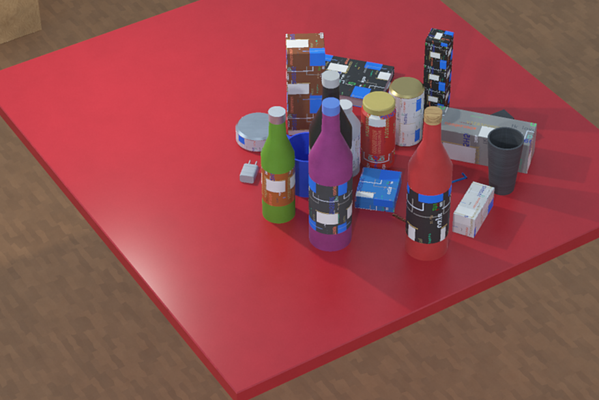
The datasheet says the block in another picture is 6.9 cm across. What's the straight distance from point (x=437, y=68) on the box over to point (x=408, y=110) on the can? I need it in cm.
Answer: I get 11 cm.
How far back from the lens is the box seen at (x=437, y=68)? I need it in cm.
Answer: Looks like 331 cm.
